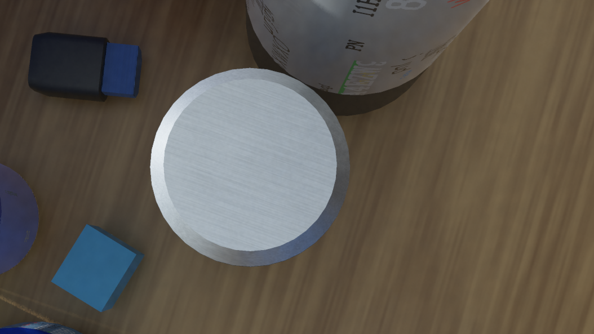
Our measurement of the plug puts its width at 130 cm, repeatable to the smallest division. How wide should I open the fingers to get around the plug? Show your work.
130 cm can't be right, so I'll go by the picture.
Depth ~ 29.9 cm
Opposite edges: (82, 99), (88, 36)
Size in the image = sqrt((88 - 82)**2 + (99 - 36)**2) = 63 px
Focal length ~ 680 px
True size = depth * size in the image / focal length = 29.9 * 63 / 680 = 2.8 cm
